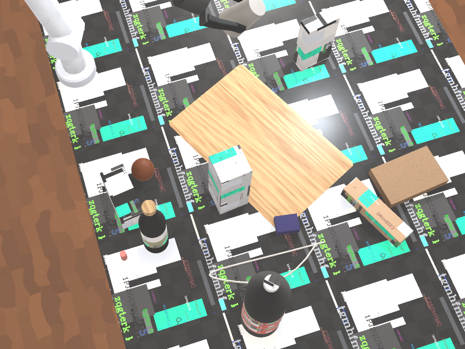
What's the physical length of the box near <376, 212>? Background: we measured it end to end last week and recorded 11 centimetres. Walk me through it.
Actual size = 11.0 cm, as given
There's nothing to calculate: the length is 11.0 cm.
